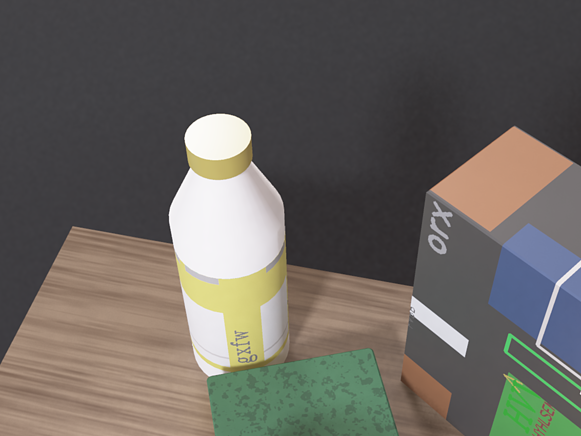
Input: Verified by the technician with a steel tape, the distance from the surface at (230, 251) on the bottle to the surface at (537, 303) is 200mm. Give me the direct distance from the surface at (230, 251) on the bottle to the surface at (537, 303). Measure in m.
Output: 0.2 metres
